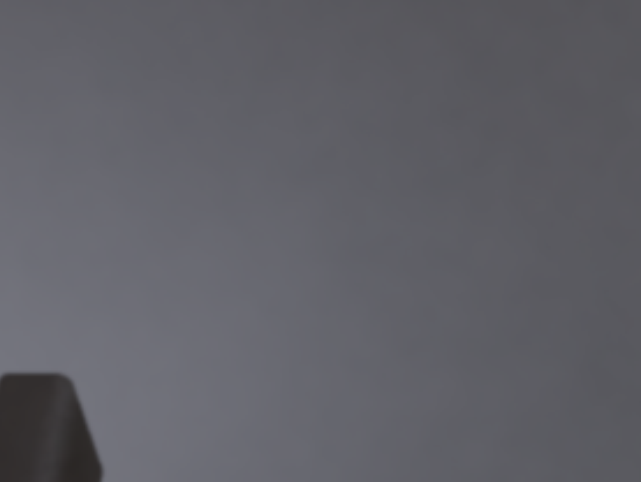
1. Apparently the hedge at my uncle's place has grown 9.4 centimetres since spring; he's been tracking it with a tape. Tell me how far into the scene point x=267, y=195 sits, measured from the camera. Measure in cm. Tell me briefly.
37 centimetres from the camera.
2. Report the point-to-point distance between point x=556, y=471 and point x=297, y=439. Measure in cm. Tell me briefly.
~9.1 centimetres
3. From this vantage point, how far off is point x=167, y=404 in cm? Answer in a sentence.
Point x=167, y=404 sits about 38.7 centimetres away.
